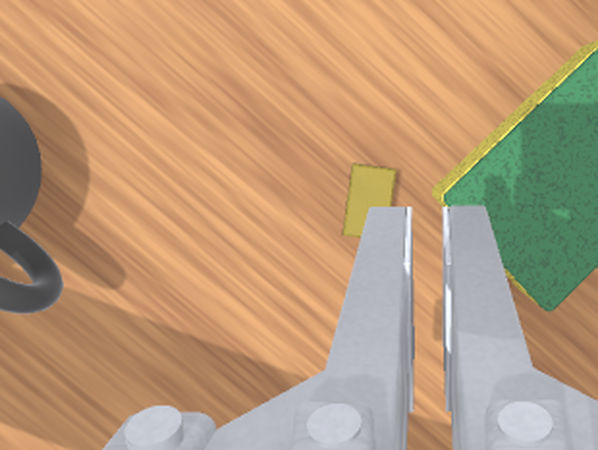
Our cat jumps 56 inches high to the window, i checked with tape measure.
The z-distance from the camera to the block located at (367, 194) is 11.9 inches.
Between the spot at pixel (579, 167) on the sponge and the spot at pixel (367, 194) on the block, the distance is 3.5 inches.
